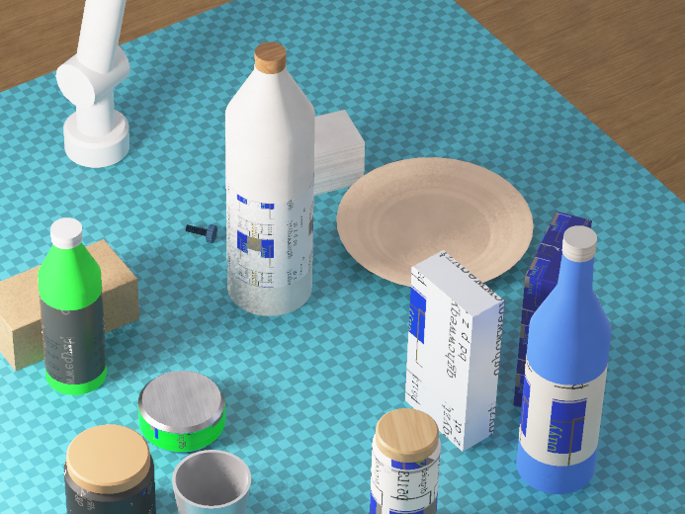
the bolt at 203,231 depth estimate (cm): 286
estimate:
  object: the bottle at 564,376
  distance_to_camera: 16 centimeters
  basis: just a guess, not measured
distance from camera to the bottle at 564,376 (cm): 251
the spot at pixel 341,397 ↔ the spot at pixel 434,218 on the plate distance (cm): 28
